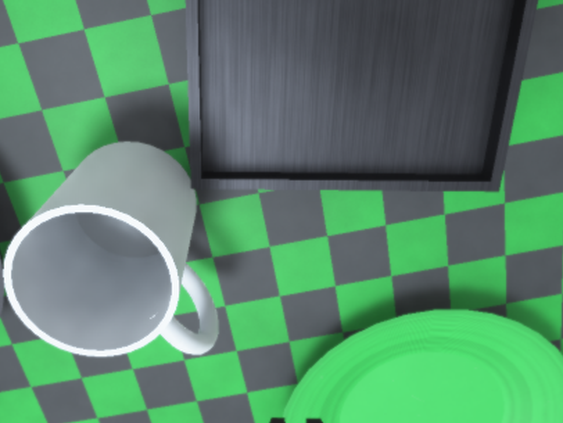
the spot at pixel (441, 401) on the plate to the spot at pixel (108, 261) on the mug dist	23.7 cm
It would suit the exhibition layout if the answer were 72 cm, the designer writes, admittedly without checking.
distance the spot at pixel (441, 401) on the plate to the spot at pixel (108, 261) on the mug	23.7 cm
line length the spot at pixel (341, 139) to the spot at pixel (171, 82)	9.5 cm
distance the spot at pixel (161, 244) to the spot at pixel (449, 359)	22.7 cm
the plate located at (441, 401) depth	37.2 cm
